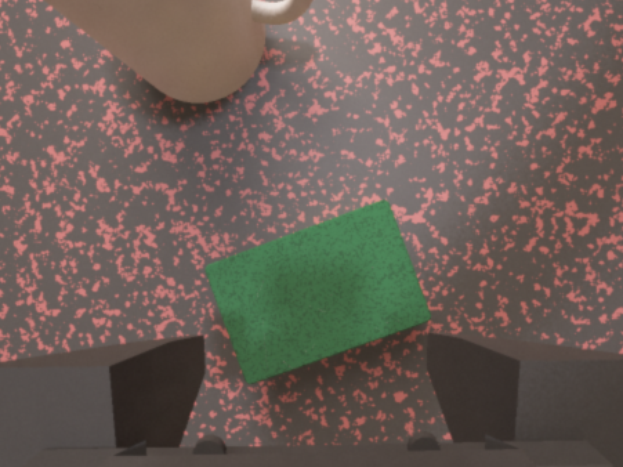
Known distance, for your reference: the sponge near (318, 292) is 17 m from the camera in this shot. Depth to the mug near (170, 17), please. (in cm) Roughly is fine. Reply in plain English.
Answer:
It's 13 cm away.
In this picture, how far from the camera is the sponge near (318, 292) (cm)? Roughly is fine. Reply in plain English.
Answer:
About 17 cm, going by the photo. Is 17 m a typo?
